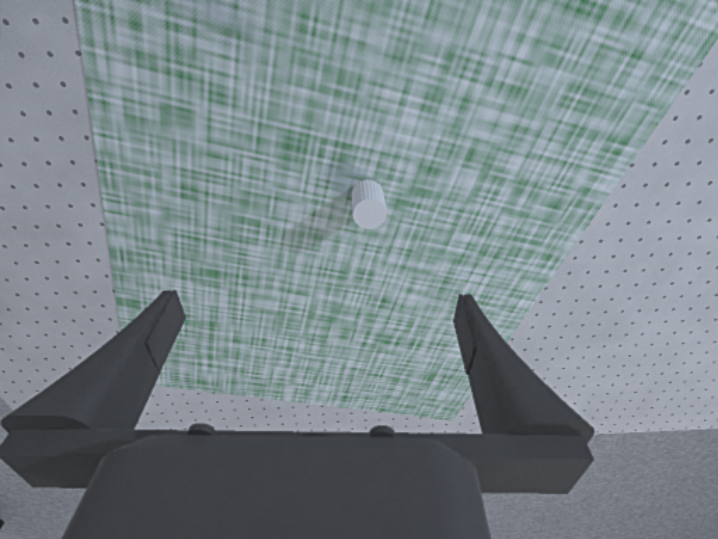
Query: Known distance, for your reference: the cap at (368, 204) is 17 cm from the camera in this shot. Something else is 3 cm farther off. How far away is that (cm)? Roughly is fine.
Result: 20 cm
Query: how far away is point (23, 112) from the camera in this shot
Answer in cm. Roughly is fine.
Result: 16 cm
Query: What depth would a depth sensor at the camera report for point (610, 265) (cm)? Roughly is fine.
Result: 22 cm
